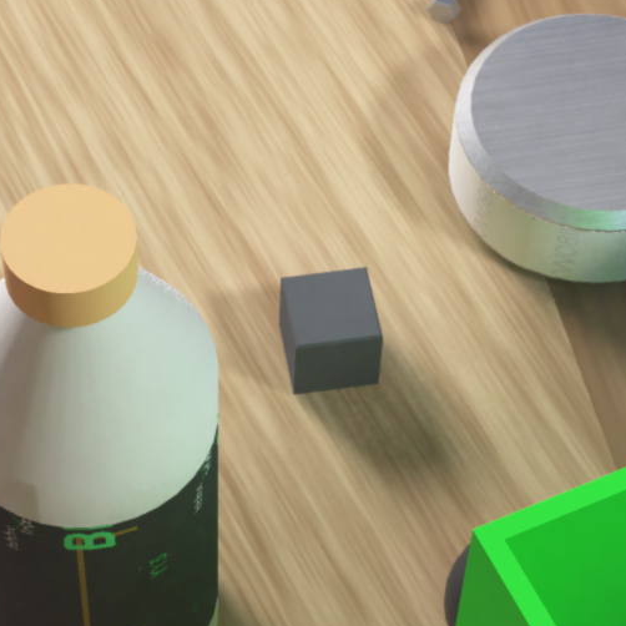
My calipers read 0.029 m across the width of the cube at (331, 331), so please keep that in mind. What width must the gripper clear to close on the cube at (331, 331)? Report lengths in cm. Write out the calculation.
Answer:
Actual span: about 2.9 cm (given)
Answer: 2.9 cm
